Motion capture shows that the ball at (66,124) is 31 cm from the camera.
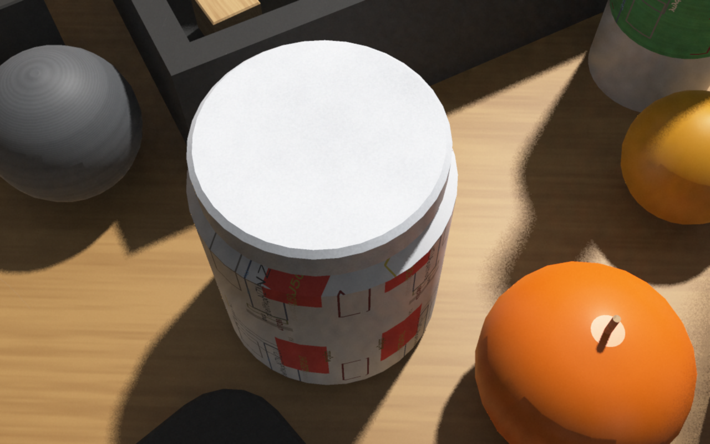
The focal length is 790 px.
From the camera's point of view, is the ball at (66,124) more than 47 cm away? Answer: no
